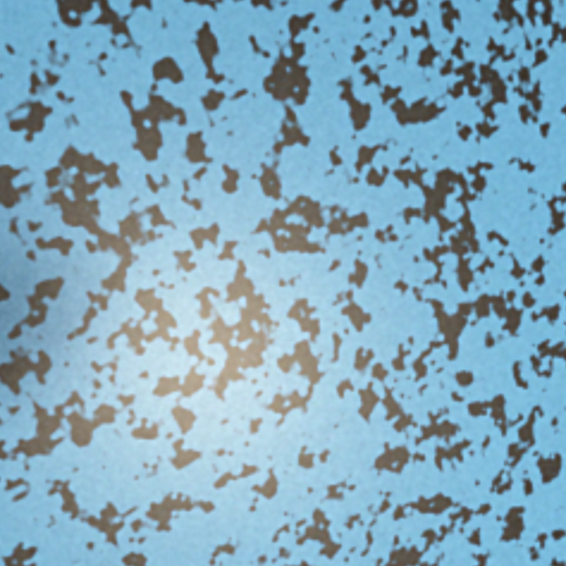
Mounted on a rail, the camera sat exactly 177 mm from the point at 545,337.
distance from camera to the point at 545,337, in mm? In camera coordinates, the point at 545,337 has a depth of 177 mm.
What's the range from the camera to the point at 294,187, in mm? The scene depth at the point at 294,187 is 148 mm.
